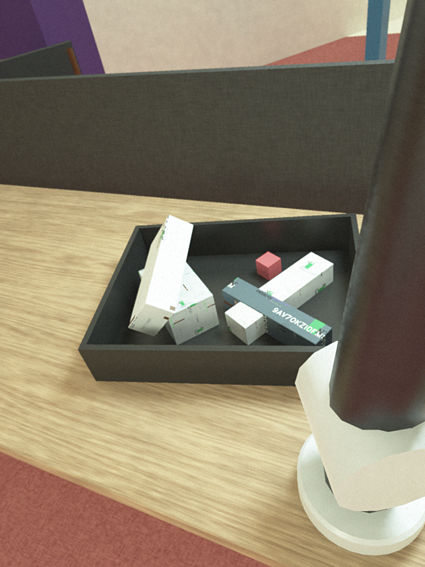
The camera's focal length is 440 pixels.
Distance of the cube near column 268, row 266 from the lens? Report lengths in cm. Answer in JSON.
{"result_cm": 74.5}
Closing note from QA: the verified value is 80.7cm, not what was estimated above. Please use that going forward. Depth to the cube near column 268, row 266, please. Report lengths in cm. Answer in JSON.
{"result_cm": 80.7}
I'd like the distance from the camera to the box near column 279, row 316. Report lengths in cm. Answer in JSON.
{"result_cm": 69.3}
